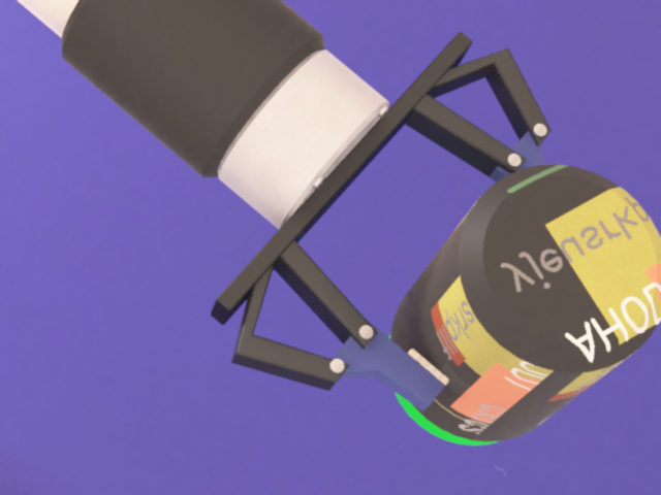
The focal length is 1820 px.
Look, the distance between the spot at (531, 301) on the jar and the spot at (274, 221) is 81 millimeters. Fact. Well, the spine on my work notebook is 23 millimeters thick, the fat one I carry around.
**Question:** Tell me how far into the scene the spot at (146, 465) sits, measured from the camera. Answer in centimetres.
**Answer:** 75.3cm

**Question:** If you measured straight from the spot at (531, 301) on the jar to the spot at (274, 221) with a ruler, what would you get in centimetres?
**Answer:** 8.1cm

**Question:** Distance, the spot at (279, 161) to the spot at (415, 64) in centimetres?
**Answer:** 32.4cm

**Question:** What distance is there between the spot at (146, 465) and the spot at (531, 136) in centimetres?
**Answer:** 31.8cm

